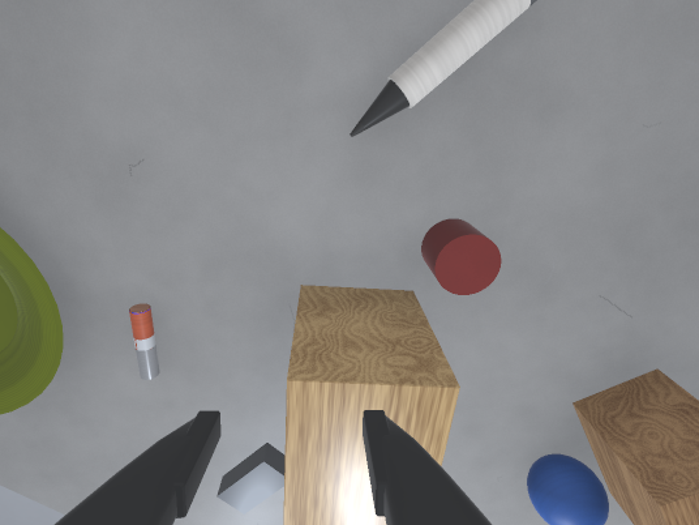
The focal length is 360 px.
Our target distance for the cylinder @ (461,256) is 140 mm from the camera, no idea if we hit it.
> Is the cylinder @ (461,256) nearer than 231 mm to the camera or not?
Yes.
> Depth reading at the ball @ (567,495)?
About 222 mm from the camera.
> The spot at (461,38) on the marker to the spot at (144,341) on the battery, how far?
Estimated: 209 mm.
